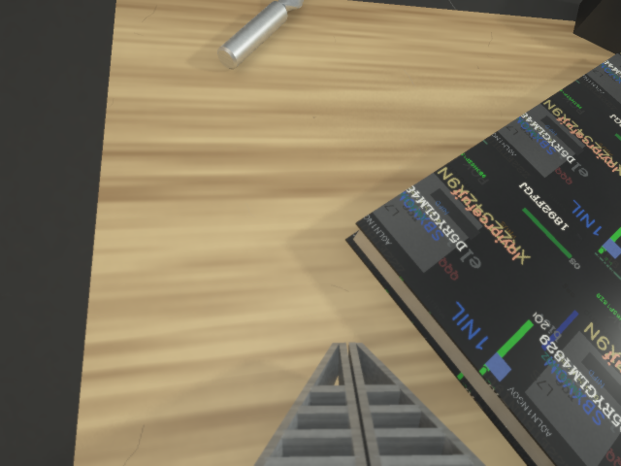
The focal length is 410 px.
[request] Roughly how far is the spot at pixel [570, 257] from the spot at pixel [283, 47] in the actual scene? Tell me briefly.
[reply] The distance from the spot at pixel [570, 257] to the spot at pixel [283, 47] is 132 millimetres.
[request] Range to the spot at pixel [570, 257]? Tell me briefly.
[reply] The range from the camera to the spot at pixel [570, 257] is 132 millimetres.
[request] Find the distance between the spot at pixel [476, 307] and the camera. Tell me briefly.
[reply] The range from the camera to the spot at pixel [476, 307] is 118 millimetres.
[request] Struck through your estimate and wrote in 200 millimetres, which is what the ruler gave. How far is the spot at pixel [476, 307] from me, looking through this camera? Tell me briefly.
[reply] The range from the camera to the spot at pixel [476, 307] is 200 millimetres.
